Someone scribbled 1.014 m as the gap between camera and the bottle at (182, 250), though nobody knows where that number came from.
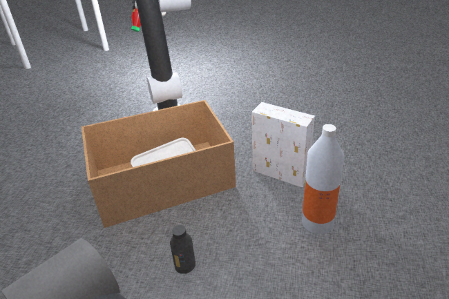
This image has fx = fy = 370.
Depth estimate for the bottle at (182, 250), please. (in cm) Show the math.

Physical span: about 4.9 cm
Endpoints: (171, 251), (193, 247)
Span in pixels = sqrt((193 - 171)^2 + (251 - 247)^2) = 22 px
Depth = focal length * physical span / span in pixels = 370 * 4.9 / 22 = 82.4 cm
